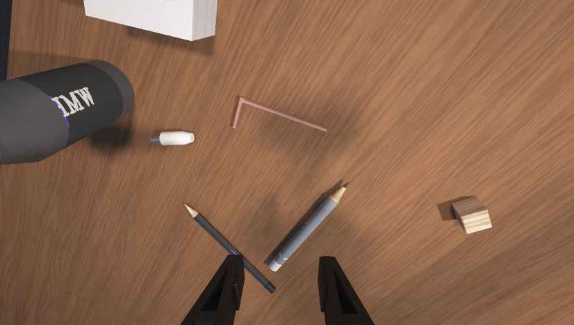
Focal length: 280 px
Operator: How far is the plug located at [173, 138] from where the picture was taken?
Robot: About 9 inches.
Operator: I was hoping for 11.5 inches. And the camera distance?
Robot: Maybe 9 inches.
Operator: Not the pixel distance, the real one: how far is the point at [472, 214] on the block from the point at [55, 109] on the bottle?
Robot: I get 11.5 inches.
